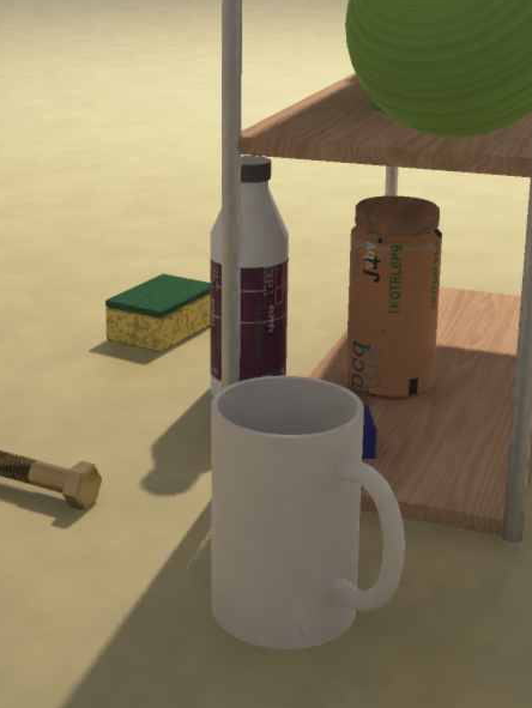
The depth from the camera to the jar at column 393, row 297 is 0.84 meters.
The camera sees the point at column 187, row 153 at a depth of 1.707 meters.
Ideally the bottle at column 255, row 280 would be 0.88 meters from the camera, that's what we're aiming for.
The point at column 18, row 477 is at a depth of 0.752 meters.
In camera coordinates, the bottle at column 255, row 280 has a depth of 0.853 meters.
